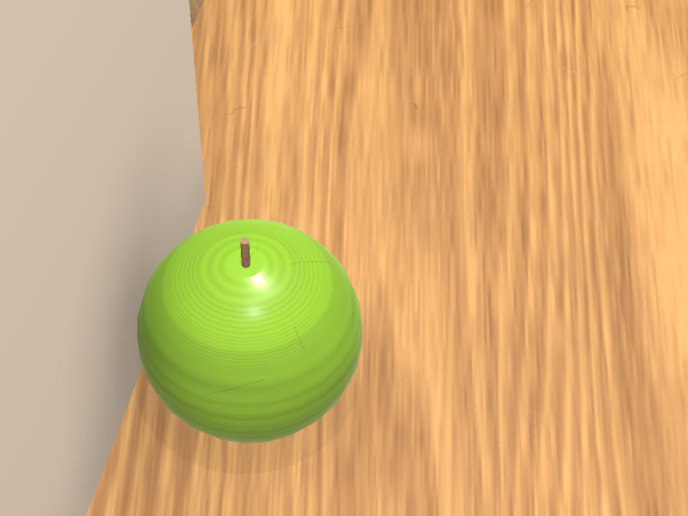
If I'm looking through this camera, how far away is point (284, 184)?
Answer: 65.9 centimetres
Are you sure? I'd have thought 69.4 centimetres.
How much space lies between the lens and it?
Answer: 65.9 centimetres
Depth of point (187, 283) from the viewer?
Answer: 55.9 centimetres
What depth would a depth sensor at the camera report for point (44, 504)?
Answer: 53.1 centimetres
